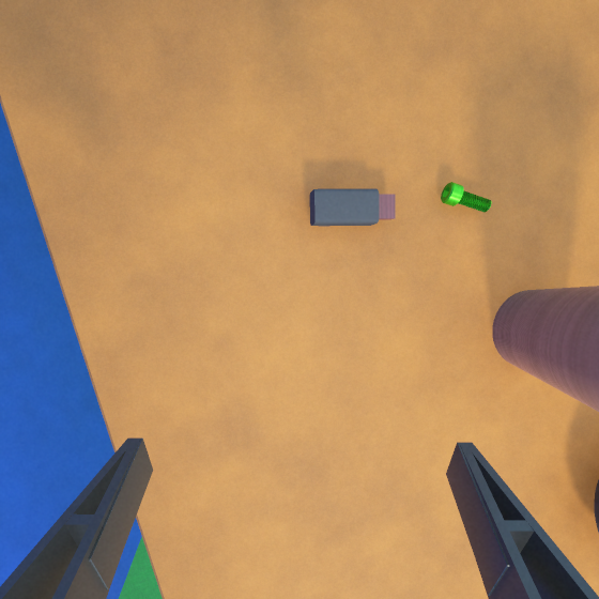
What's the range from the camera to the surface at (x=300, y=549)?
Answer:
~0.232 meters.
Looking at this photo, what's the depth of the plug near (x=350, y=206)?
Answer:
~0.203 meters.
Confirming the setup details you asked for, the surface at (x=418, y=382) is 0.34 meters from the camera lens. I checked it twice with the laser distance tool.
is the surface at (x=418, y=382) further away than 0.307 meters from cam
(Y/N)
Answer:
Y.
